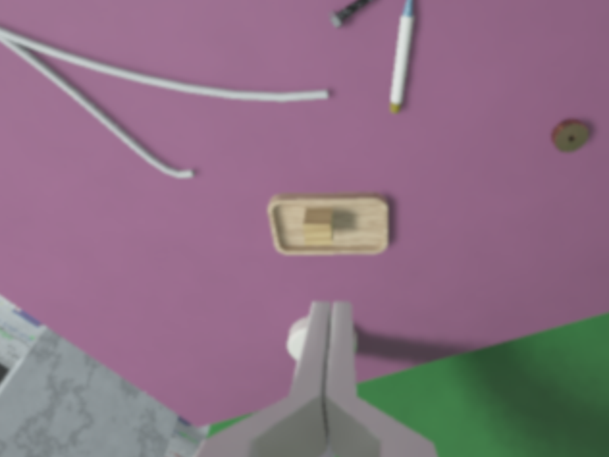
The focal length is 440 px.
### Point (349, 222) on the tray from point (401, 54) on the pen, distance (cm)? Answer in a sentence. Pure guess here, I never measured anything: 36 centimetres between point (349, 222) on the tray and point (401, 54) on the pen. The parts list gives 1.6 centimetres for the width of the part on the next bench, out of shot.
In the real scene, point (349, 222) on the tray and point (401, 54) on the pen are separated by 19 centimetres, point to point.

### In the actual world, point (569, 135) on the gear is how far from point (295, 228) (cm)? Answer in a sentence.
A straight line from point (569, 135) on the gear to point (295, 228) would be 28.7 centimetres long.

